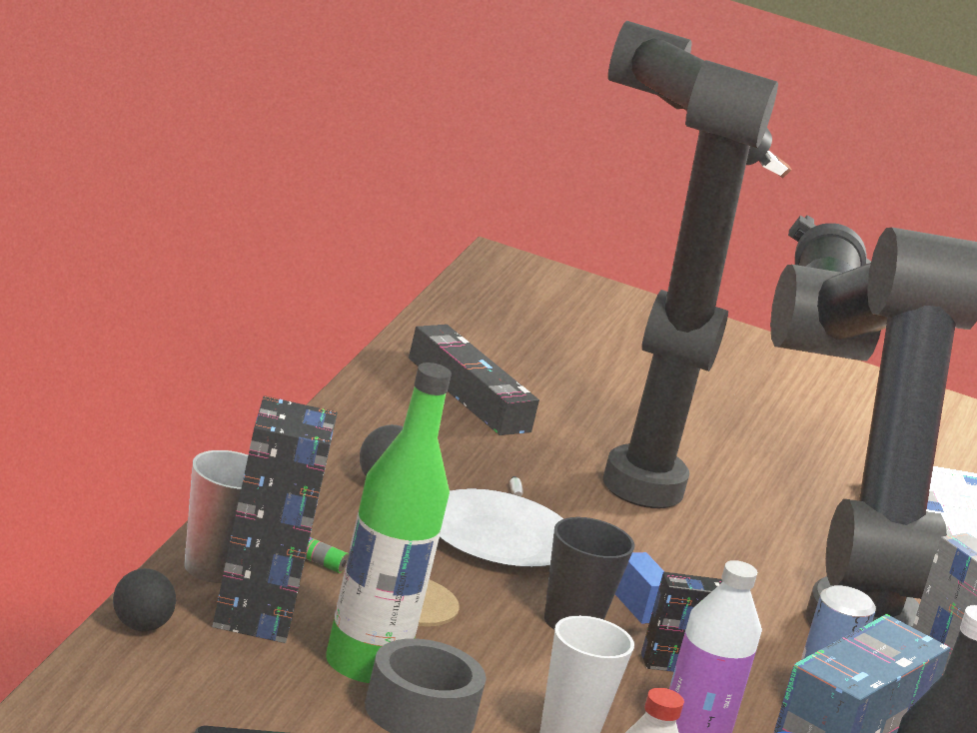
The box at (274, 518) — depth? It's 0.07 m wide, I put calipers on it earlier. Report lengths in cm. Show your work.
Real span = 7.0 cm (as stated)
Opposite edges: (237, 511), (310, 527)
Span in pixels = √((310 - 237)² + (527 - 511)²) = 75 px
Focal length ≈ 3200 px
Depth = focal length × real span / span in pixels = 3200 × 7.0 / 75 = 298.7 cm
